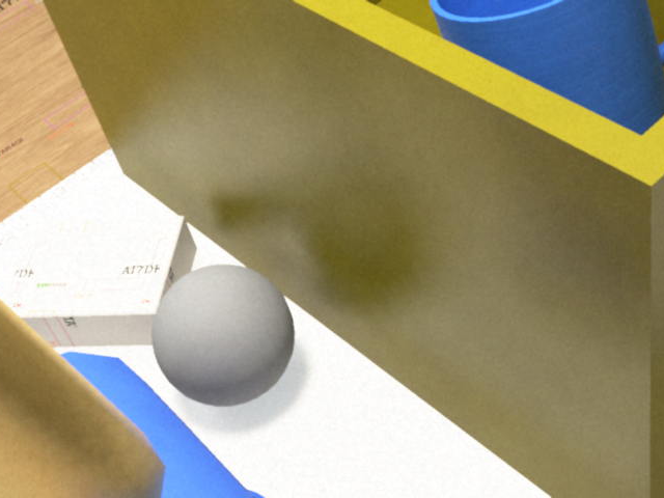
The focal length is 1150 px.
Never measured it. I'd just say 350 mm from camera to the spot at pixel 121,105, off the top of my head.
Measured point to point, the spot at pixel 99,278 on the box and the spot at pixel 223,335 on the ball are 113 mm apart.
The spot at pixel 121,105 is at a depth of 604 mm.
